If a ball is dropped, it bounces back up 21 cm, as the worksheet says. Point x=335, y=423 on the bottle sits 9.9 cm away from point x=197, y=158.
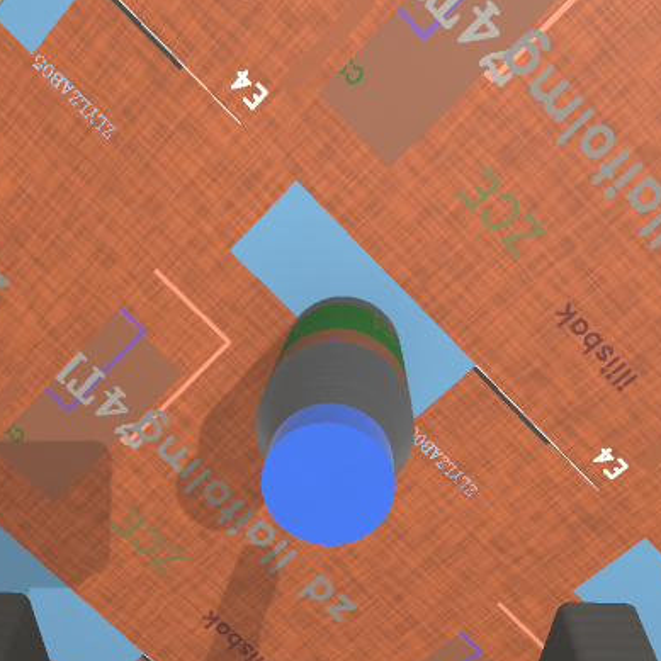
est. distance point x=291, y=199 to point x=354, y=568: 10.7 cm
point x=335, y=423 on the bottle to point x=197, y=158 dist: 9.9 cm
